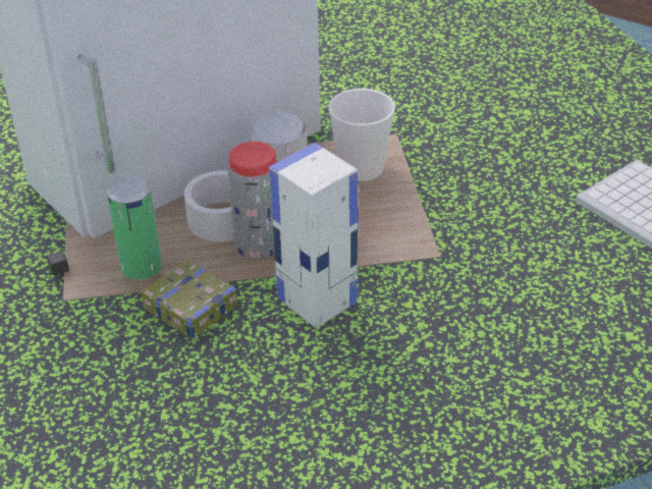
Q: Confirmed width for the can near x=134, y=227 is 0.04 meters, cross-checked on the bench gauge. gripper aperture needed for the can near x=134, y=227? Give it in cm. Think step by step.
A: Physical size = 4.0 cm (given)
There's nothing to calculate: the width is 4.0 cm.
